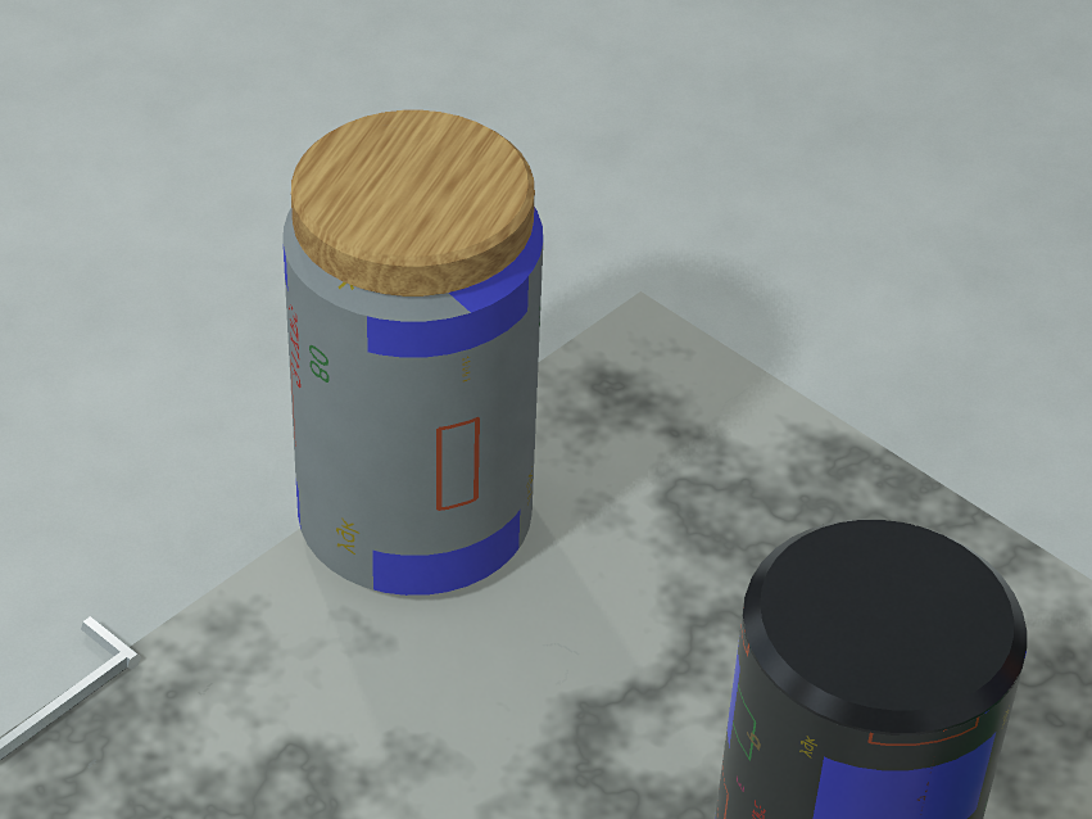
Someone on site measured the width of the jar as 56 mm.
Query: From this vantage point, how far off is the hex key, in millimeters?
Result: 578 mm
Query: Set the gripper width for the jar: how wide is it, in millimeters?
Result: 56 mm
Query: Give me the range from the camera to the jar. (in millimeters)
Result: 543 mm
